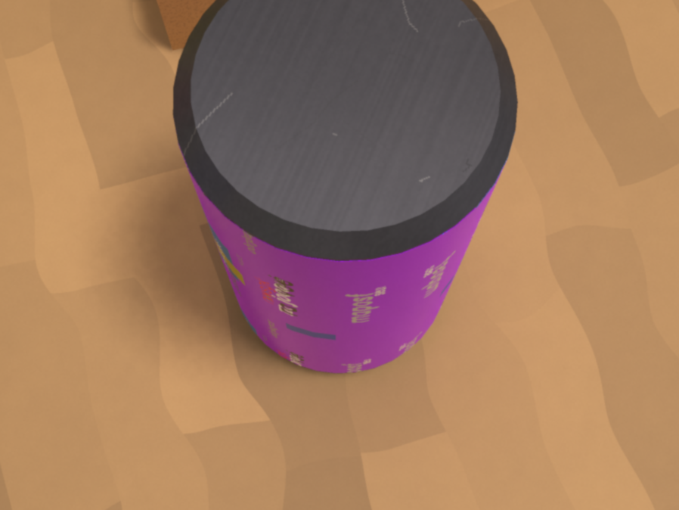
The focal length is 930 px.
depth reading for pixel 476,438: 0.27 metres.
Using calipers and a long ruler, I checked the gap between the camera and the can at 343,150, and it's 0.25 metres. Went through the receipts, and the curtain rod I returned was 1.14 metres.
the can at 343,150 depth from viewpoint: 0.25 metres.
